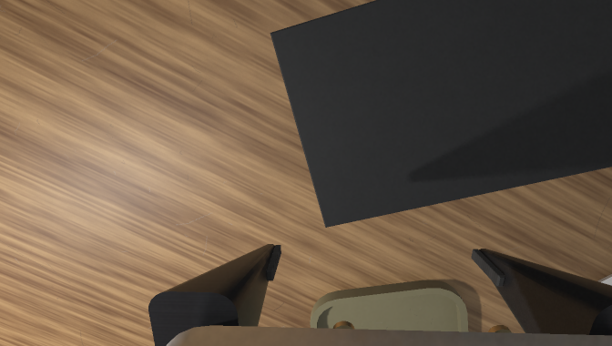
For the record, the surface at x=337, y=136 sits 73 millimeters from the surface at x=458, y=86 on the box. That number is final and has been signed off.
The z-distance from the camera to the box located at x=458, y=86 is 153 millimeters.
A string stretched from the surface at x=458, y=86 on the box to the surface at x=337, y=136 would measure 73 millimeters.
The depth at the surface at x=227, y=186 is 261 millimeters.
